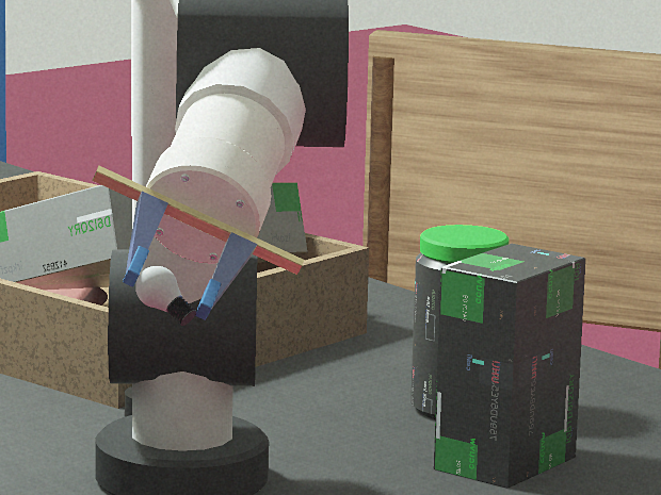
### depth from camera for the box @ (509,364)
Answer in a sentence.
Measured from the camera, the box @ (509,364) is 1.97 meters away.

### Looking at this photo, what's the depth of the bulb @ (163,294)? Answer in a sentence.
In camera coordinates, the bulb @ (163,294) has a depth of 1.52 meters.

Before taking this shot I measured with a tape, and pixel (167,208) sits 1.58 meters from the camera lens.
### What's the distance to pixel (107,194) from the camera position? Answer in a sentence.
The camera sees pixel (107,194) at a depth of 2.2 meters.

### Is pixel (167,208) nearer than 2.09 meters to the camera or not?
yes

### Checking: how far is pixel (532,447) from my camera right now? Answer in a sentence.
The z-distance from the camera to pixel (532,447) is 2.01 meters.

